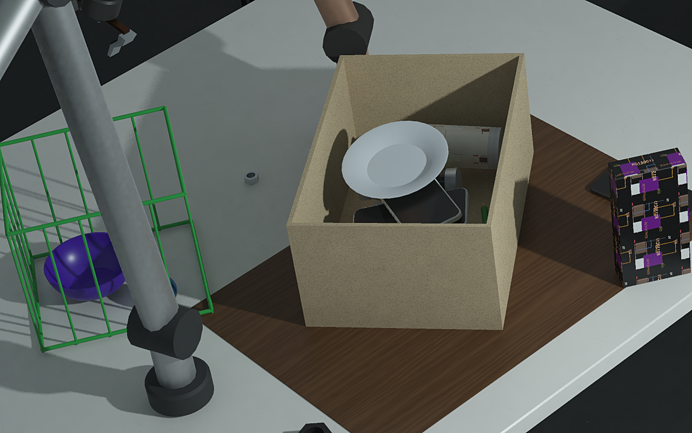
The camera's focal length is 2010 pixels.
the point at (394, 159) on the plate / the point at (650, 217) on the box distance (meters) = 0.36
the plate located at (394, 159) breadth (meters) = 0.14
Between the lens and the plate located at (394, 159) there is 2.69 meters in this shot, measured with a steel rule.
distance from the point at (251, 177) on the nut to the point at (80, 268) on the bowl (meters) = 0.29
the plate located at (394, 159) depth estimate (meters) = 2.69
